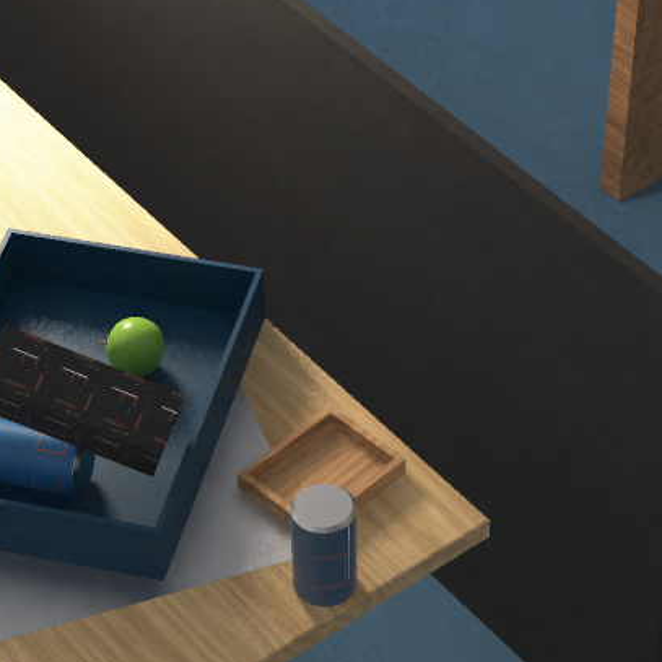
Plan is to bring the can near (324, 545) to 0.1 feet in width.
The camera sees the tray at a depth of 8.6 feet.
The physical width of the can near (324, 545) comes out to 0.2 feet.
